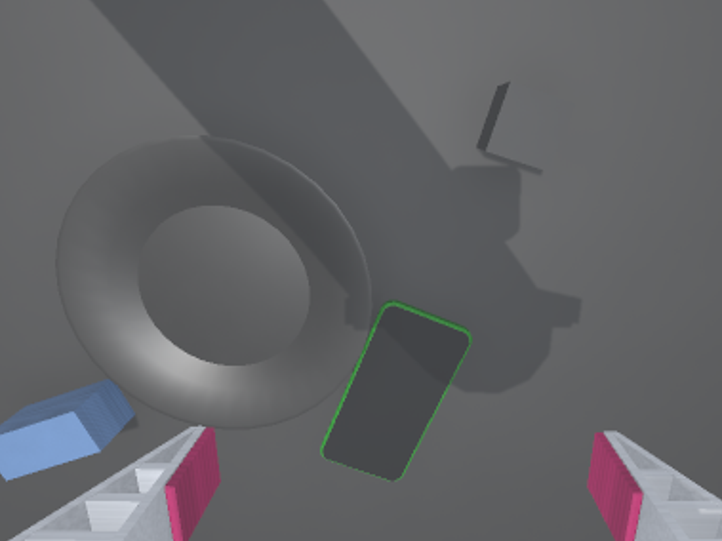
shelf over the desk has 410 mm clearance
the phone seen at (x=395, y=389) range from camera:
348 mm
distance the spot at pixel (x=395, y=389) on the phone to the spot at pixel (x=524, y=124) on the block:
208 mm
